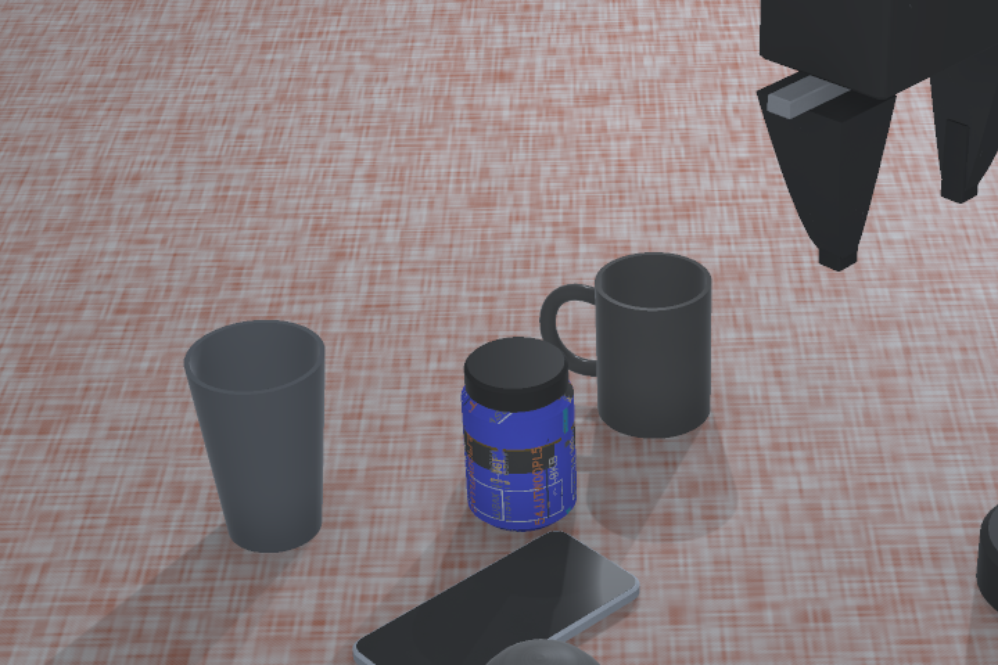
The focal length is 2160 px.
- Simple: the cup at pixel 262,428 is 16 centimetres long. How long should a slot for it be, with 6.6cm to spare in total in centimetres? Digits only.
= 22.6
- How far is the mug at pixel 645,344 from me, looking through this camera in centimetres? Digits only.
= 155.4
